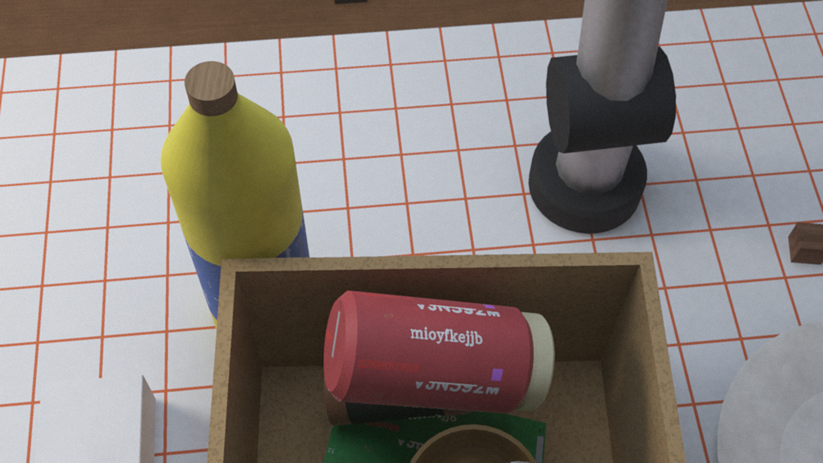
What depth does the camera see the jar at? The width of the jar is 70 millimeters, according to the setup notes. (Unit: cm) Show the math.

Physical size ≈ 7.0 cm (given)
Edge pixels: (435, 407), (443, 300)
Size in pixels = √((443 − 435)² + (407 − 300)²) = 107 px
Focal length ≈ 1070 px
Distance from the camera = focal length × physical size / size in pixels = 1070 × 7.0 / 107 = 70.0 cm
